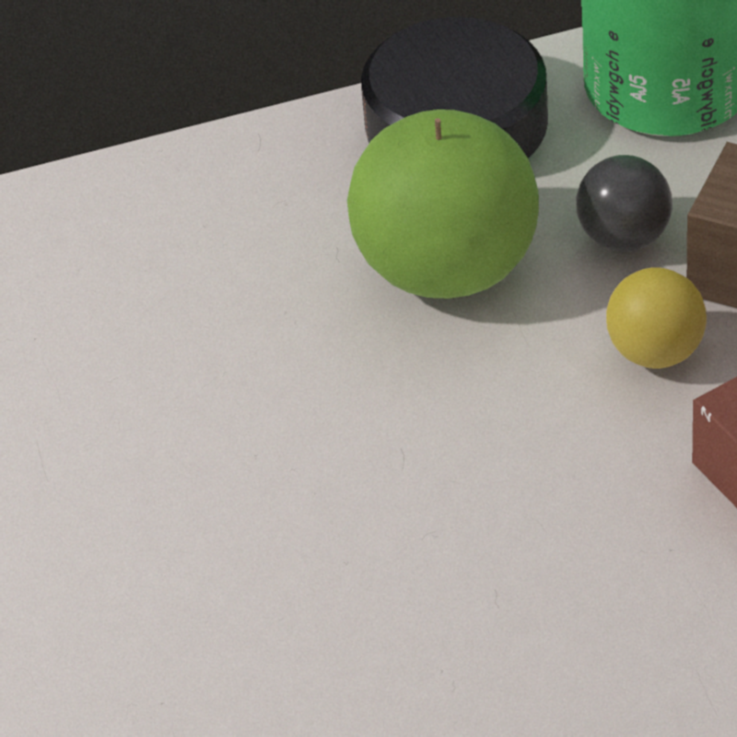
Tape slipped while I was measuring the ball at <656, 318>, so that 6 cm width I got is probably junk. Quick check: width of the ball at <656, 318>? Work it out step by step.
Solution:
Depth ≈ 125.1 cm
Endpoints: (606, 317), (706, 317)
Span in the image = 706 − 606 = 100 px
Focal length ≈ 2970 px
Real span = depth × span in the image / focal length = 125.1 × 100 / 2970 = 4.2 cm
